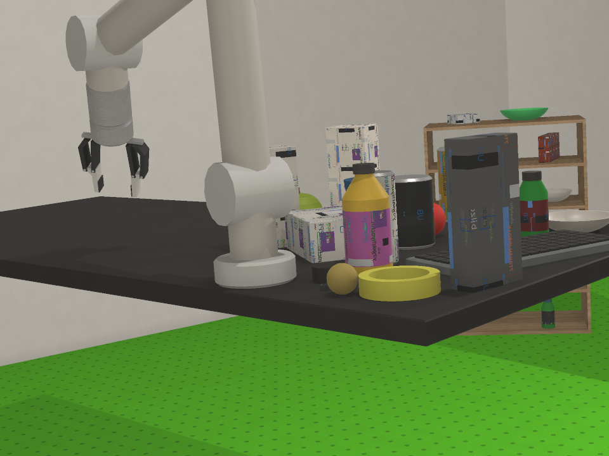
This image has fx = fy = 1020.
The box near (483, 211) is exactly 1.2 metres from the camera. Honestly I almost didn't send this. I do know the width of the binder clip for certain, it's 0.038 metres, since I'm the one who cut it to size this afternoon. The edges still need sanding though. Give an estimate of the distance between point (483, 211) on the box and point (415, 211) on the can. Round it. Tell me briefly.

It comes to 0.3 metres.

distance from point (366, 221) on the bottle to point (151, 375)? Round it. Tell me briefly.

Straight line: 2.1 metres.

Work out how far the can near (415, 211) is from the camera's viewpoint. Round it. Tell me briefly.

It's 1.5 metres away.

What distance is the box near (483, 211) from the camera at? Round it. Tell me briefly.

Using the given value, 1.2 metres.

